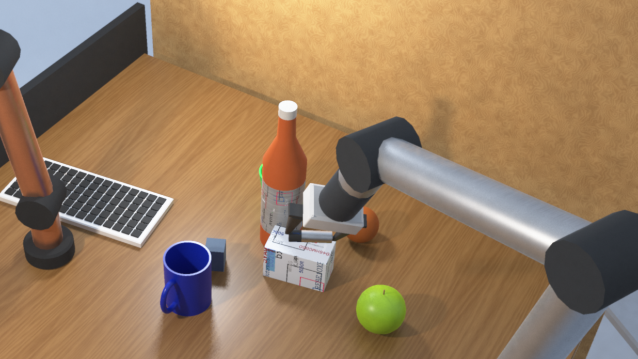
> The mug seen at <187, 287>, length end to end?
0.13 m or so.
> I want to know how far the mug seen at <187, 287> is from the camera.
Maybe 1.58 m.
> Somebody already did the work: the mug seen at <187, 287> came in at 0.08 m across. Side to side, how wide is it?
I'll go with the given 0.08 m.
